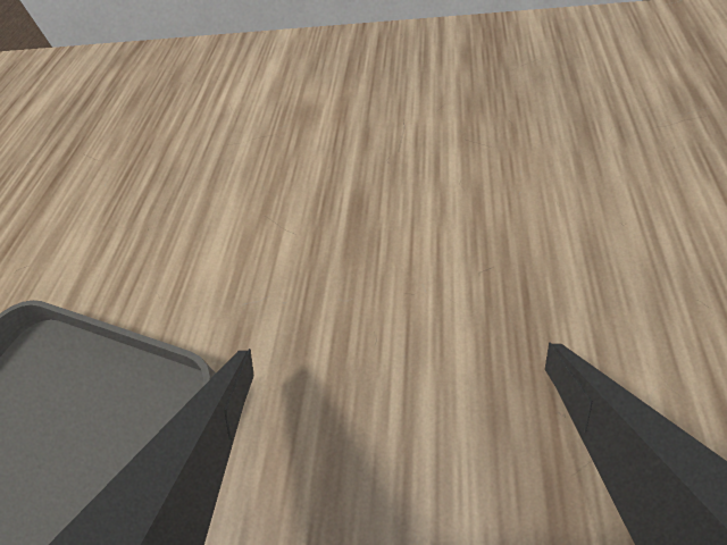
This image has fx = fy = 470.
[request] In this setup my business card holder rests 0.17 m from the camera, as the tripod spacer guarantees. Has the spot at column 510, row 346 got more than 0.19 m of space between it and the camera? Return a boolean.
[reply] False
